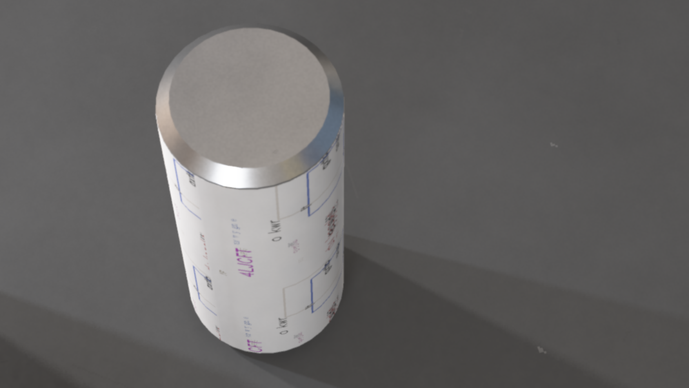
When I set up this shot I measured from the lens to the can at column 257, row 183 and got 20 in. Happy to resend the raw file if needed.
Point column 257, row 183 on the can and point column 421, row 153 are 6.7 in apart.
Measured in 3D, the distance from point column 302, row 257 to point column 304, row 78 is 2.7 in.
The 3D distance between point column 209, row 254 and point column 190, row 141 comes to 2.4 in.
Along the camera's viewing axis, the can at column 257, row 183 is 20 in out.
